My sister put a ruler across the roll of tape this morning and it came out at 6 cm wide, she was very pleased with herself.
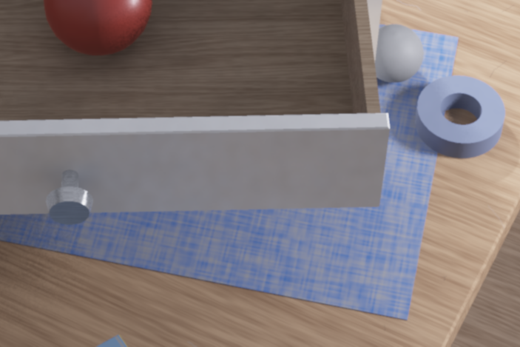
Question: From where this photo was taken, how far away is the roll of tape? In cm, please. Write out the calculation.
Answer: Real size: about 6.0 cm (given)
Opposite edges: (417, 107), (502, 125)
Size in the image = sqrt((502 - 417)^2 + (125 - 107)^2) = 87 px
Focal length: about 1830 px
Distance = focal length * real size / size in the image = 1830 * 6.0 / 87 = 126.2 cm
